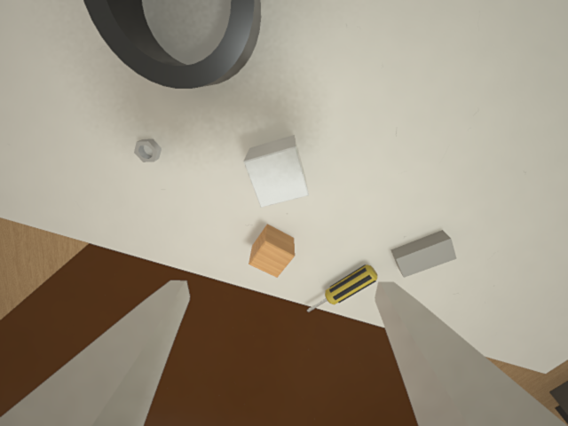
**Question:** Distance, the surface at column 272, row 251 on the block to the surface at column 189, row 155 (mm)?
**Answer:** Between the surface at column 272, row 251 on the block and the surface at column 189, row 155, the distance is 125 millimeters.

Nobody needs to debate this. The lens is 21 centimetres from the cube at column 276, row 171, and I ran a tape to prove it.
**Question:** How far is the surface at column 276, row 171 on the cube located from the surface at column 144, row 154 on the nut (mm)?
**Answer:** The straight-line distance between the surface at column 276, row 171 on the cube and the surface at column 144, row 154 on the nut is 134 millimeters.

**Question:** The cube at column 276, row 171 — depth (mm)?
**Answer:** The camera is separated from the cube at column 276, row 171 by 210 millimeters.

